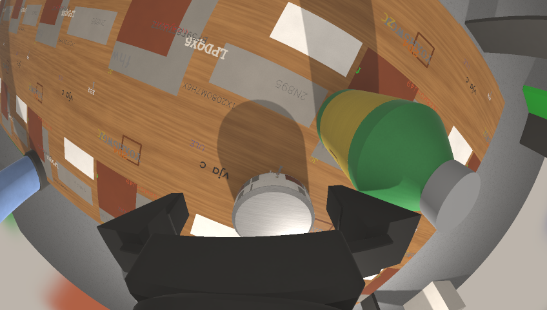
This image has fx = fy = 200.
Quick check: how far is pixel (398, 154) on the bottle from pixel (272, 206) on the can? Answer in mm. 128 millimeters
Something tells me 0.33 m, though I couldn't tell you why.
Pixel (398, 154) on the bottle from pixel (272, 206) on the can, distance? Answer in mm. 128 millimeters
